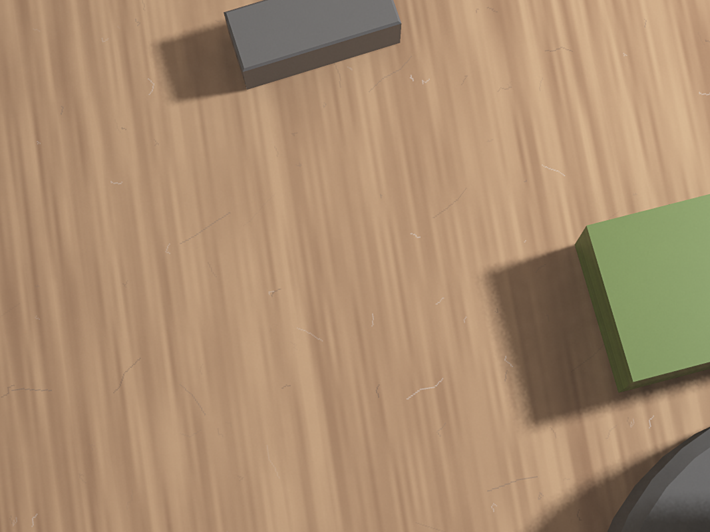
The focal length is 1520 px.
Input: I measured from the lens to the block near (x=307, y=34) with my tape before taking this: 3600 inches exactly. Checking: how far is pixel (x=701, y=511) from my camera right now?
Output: The depth is 16.5 inches.
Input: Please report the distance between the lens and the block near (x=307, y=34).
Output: That 3600 inches doesn't fit this picture. I'd estimate 18.3 inches.
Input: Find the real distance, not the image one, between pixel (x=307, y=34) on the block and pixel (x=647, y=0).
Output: Approximately 4.4 inches.
